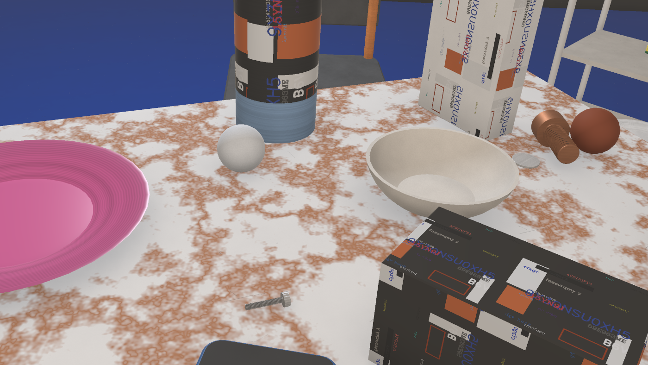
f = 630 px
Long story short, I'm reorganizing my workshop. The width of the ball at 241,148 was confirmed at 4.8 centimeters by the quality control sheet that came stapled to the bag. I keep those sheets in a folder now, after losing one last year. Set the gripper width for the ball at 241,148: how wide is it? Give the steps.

True span = 4.8 cm, as given
So the width is 4.8 cm.
